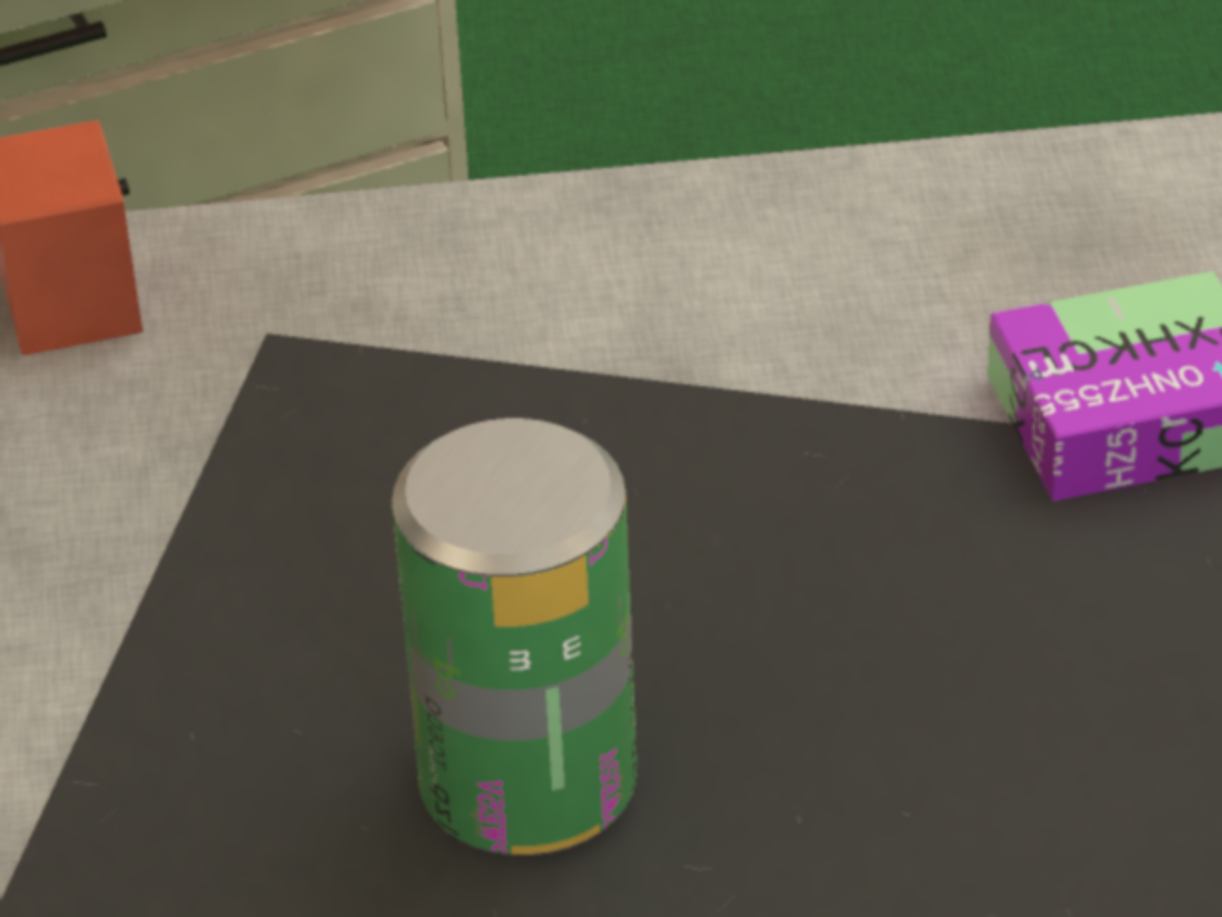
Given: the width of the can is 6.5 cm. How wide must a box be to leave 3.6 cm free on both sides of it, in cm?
13.7 cm
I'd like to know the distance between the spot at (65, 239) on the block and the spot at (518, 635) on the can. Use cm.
roughly 30.3 cm
